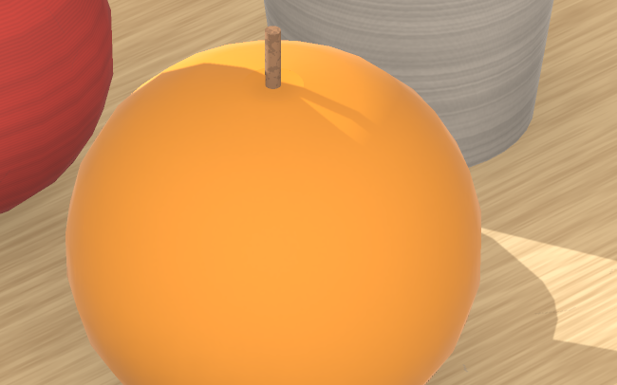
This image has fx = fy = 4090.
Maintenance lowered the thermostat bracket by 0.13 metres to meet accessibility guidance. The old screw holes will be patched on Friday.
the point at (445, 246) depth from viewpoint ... 0.636 metres.
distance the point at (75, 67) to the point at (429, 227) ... 0.084 metres.
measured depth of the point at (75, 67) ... 0.688 metres.
